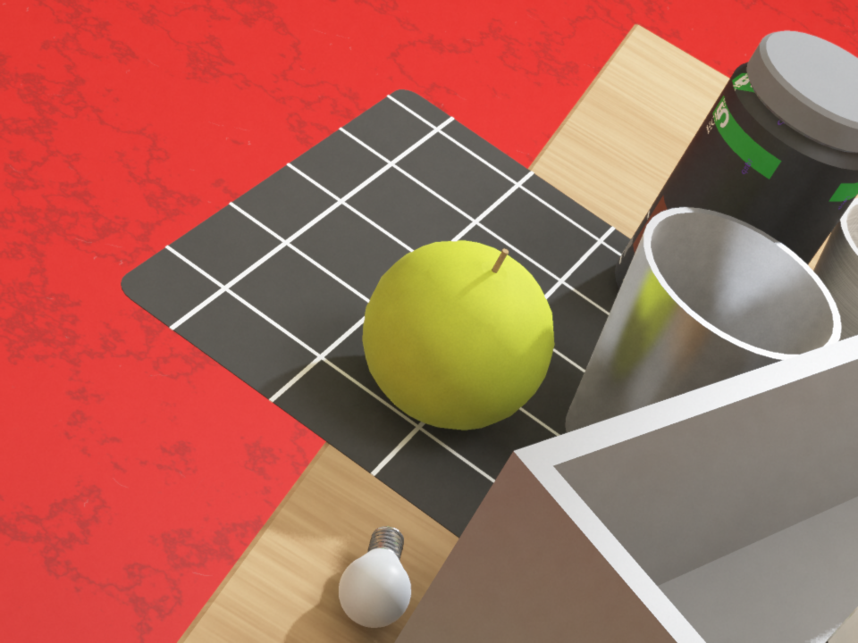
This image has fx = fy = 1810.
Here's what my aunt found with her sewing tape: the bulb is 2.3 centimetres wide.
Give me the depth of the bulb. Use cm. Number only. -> 61.7
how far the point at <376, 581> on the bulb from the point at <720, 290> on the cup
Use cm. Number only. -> 22.1
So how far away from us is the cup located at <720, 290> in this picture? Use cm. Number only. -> 75.5
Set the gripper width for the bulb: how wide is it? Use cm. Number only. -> 2.3
